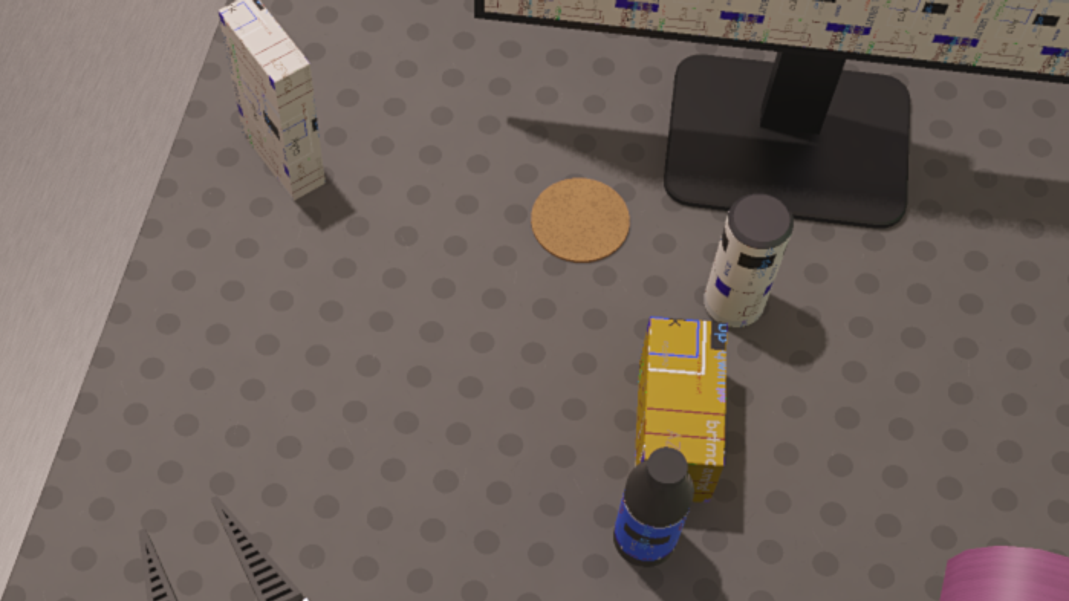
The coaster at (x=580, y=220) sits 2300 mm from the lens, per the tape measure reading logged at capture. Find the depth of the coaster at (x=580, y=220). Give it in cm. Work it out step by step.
Distance from the camera = 230.0 cm (given)
There's nothing to calculate: the depth is 230.0 cm.
